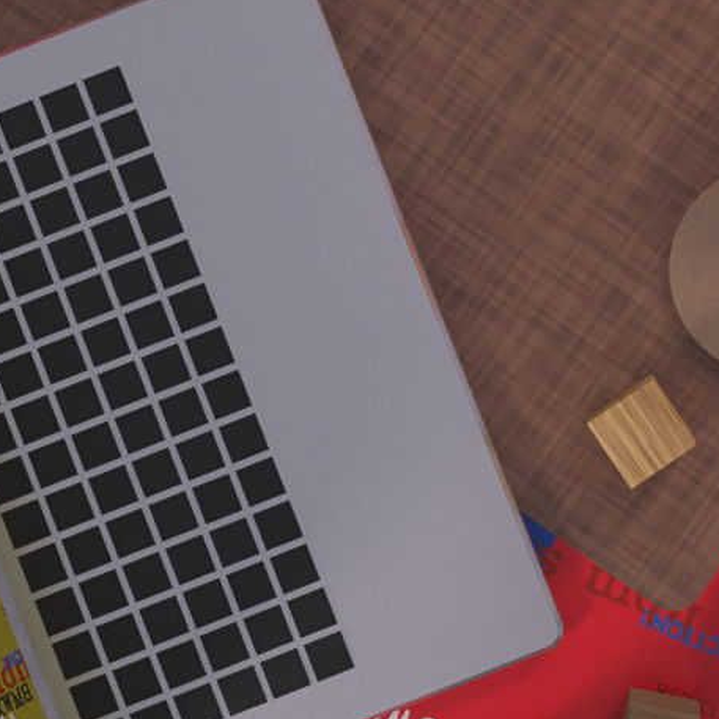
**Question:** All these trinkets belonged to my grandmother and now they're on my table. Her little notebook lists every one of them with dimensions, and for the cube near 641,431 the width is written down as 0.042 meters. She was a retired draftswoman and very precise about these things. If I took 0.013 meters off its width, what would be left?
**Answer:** 0.029 meters

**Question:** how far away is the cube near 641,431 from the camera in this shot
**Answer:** 1.124 meters

